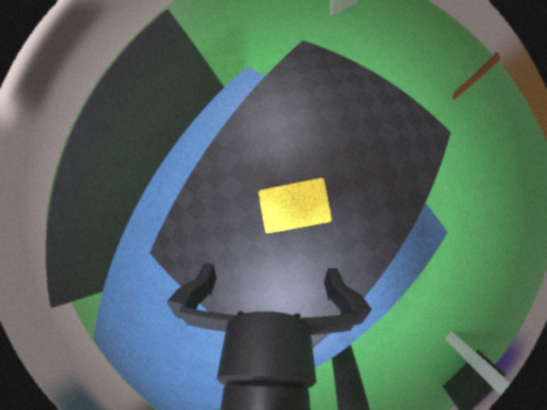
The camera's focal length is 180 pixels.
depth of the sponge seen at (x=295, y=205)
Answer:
24.9 centimetres
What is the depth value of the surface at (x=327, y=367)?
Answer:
101.5 centimetres
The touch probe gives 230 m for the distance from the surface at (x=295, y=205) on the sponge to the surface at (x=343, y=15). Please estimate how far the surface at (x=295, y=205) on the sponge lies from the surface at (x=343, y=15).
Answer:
Roughly 228.7 centimetres. The 230 m figure must have the wrong number or unit.
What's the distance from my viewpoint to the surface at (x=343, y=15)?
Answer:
109.8 centimetres
